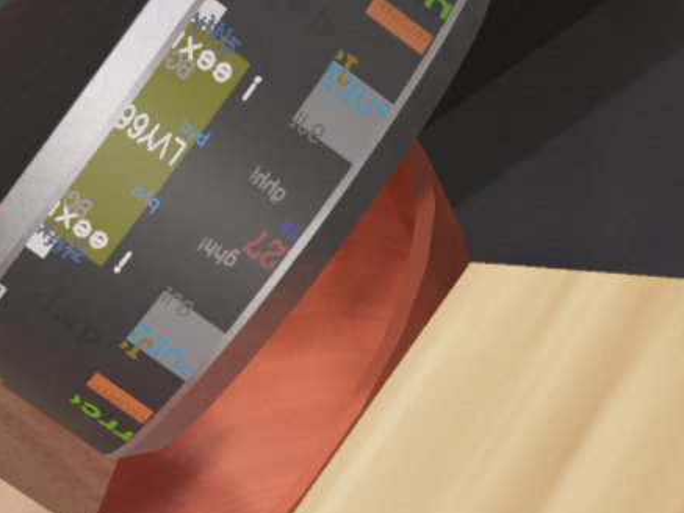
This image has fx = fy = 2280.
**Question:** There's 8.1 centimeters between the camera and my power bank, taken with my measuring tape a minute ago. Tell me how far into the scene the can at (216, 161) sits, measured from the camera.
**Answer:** 26.5 centimeters

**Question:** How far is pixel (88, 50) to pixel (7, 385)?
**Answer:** 15.6 centimeters

